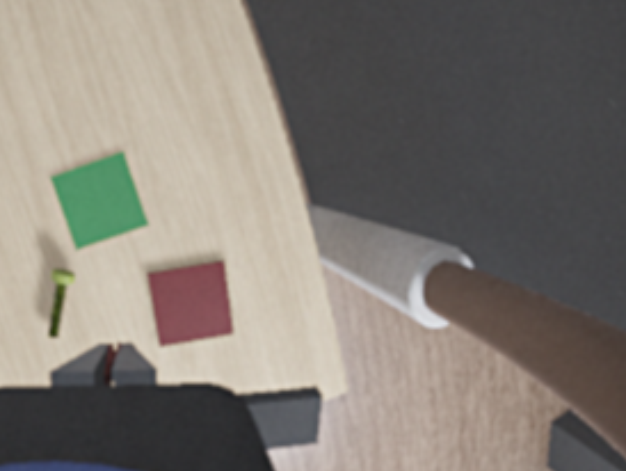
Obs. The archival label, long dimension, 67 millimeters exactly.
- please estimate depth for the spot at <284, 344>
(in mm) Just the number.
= 511
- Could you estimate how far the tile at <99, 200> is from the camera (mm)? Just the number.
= 424
